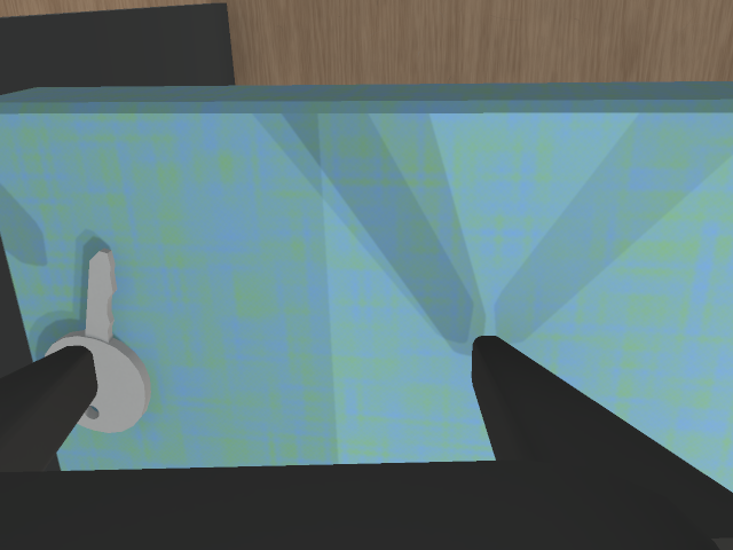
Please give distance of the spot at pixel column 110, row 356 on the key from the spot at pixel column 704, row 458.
13.4 cm

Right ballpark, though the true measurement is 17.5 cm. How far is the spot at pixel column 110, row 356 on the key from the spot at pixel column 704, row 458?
17.5 cm

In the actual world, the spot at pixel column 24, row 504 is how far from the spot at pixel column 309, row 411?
13.8 cm

